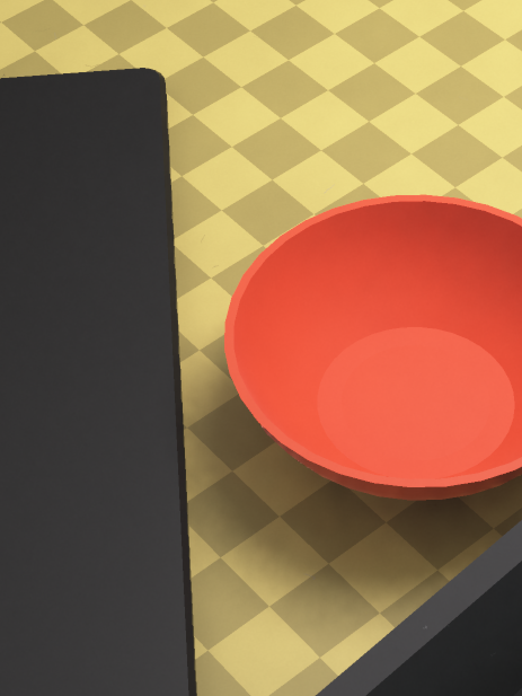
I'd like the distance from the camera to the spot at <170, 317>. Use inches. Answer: 25.4 in
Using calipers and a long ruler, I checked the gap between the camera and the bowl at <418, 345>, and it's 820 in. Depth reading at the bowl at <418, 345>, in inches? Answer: About 25.3 in, going by the photo. Is 820 in a typo?
